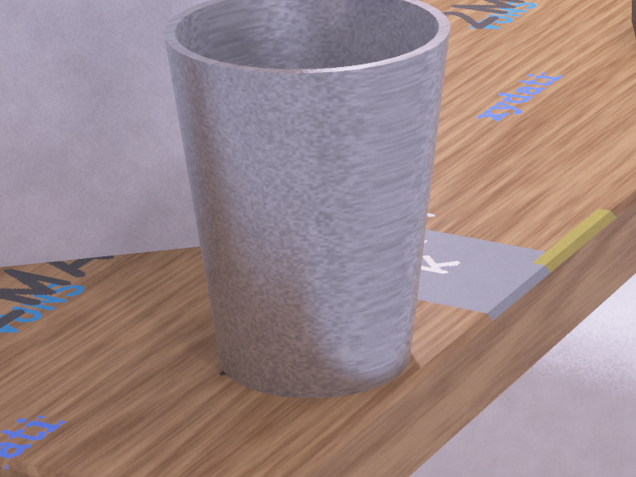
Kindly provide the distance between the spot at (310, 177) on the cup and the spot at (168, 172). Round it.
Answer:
~5 in
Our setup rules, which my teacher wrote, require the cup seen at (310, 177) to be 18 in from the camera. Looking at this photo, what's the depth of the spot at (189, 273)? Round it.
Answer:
~30 in
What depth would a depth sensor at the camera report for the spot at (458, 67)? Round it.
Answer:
~37 in
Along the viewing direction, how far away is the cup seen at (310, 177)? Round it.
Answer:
~26 in
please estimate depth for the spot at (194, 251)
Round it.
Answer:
~31 in
